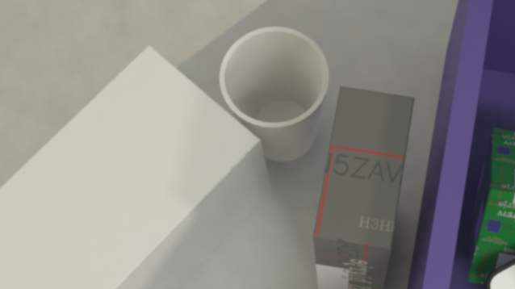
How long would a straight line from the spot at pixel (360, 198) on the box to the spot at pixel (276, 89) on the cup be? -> About 0.22 meters, straight-line.
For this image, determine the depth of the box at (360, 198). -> Looks like 0.48 meters.
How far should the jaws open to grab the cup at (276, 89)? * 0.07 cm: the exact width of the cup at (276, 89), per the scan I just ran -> About 0.07 meters, going by the photo. Is 0.07 cm a typo?
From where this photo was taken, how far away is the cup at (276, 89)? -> Looks like 0.68 meters.
